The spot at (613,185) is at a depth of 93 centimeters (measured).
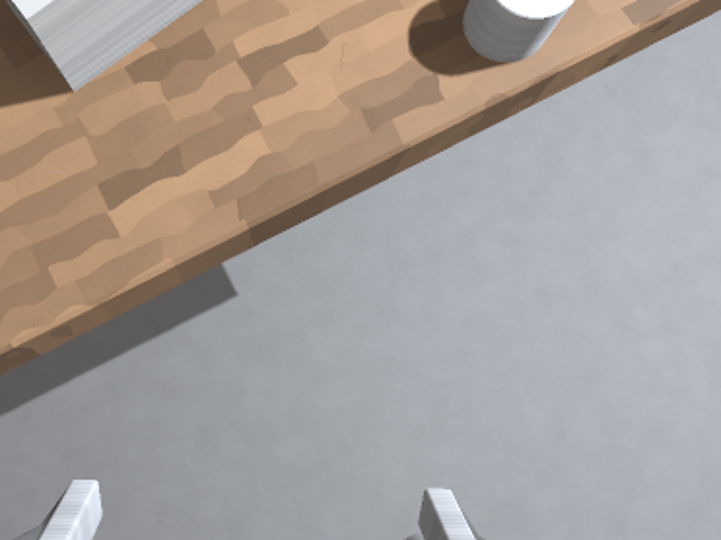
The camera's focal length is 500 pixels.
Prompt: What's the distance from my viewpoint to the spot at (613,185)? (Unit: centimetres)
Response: 93 centimeters

